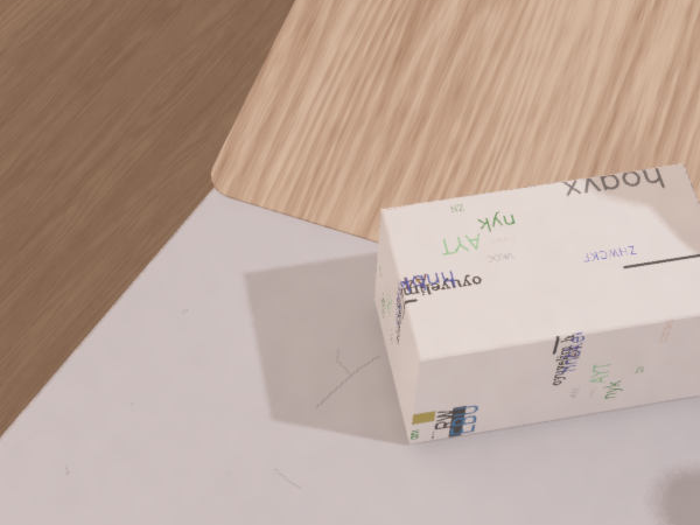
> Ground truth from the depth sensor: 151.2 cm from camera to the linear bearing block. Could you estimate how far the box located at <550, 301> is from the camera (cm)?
64.7
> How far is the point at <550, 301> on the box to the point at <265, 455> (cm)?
14.1
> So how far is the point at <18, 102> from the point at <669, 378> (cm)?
141.9
